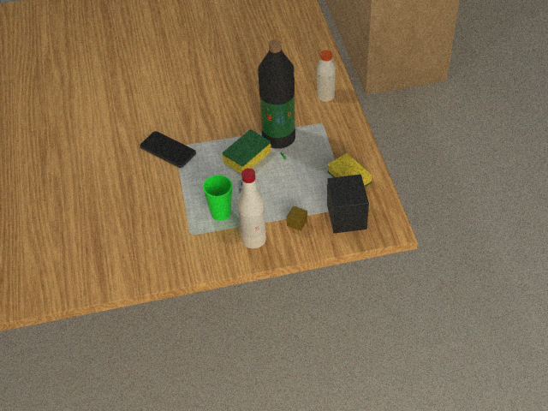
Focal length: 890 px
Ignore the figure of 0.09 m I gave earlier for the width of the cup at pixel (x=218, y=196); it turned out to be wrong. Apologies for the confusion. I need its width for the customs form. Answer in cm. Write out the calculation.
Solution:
Depth ≈ 208.4 cm
Opposite edges: (205, 197), (231, 197)
Size in pixels = 231 - 205 = 26 px
Real size = depth × size in pixels / focal length = 208.4 × 26 / 890 = 6.1 cm
